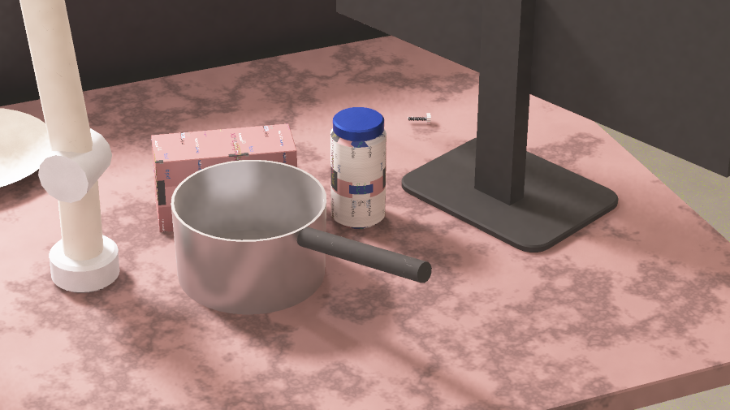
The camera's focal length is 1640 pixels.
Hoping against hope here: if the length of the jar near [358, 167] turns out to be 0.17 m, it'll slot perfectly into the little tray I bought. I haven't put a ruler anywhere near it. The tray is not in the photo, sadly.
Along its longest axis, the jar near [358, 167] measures 0.14 m.
